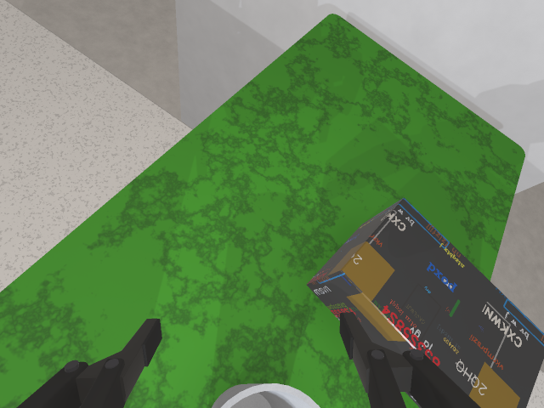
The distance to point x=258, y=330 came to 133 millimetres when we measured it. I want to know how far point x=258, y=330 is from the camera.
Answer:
133 millimetres
